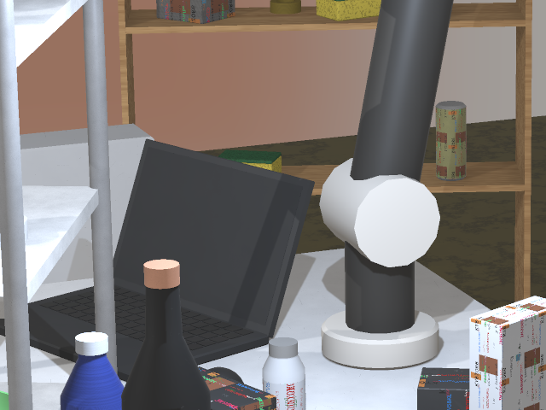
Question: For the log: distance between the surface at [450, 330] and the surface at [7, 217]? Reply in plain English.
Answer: Measured point to point, the surface at [450, 330] and the surface at [7, 217] are 0.83 m apart.

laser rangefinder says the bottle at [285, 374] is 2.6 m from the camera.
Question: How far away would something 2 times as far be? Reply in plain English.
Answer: It works out to 5.2 m.

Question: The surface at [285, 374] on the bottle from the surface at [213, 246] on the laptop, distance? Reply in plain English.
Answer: Straight-line distance, the surface at [285, 374] on the bottle to the surface at [213, 246] on the laptop: 0.44 m.

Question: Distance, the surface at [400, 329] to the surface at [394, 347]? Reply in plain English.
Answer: In the real scene, the surface at [400, 329] and the surface at [394, 347] are separated by 0.04 m, point to point.

